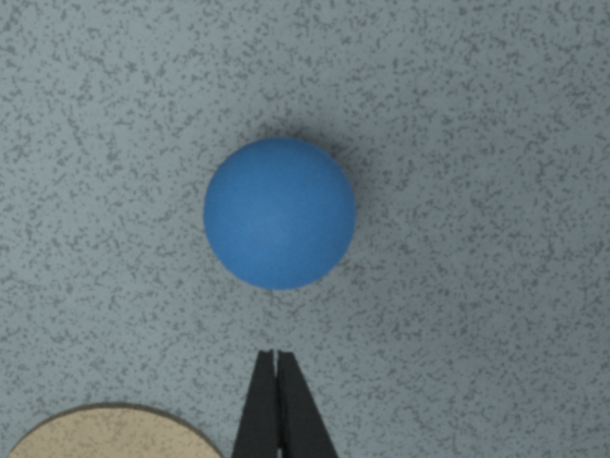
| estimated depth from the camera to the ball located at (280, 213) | 20 centimeters |
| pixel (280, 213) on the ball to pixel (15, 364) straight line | 13 centimeters |
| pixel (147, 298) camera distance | 25 centimeters |
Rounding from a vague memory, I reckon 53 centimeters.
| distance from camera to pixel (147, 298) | 25 centimeters |
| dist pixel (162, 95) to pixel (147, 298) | 7 centimeters |
